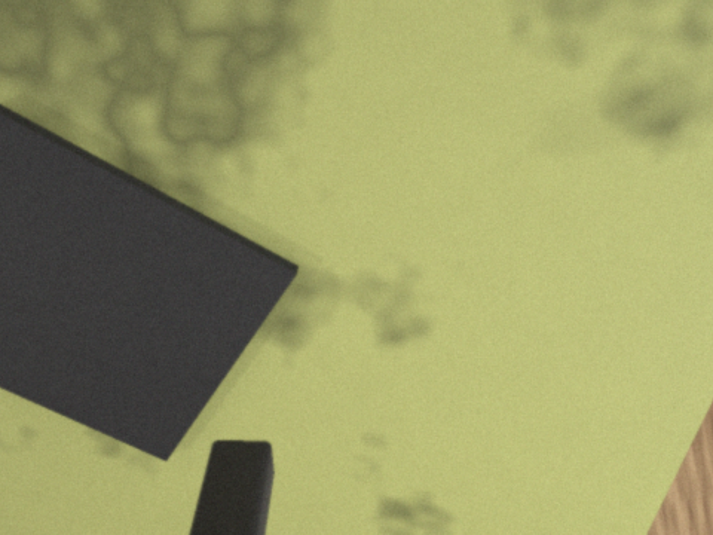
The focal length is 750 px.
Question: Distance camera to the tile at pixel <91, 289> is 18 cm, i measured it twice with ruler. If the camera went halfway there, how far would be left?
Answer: 9 cm.

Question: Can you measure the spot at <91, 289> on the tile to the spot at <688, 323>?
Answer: 15 cm.

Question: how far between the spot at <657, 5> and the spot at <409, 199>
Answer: 6 cm.

